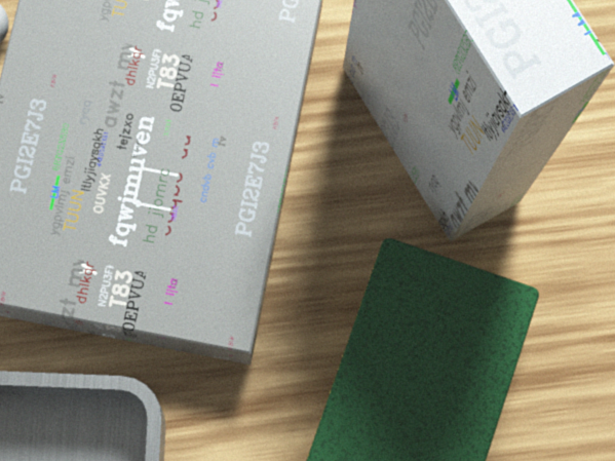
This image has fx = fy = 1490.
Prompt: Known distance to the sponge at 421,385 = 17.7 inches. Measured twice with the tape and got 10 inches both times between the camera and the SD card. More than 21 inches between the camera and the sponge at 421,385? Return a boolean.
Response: false

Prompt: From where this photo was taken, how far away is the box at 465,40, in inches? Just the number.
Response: 14.3

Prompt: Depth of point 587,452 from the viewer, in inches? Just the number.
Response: 18.4

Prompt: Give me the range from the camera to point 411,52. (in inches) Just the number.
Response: 16.2

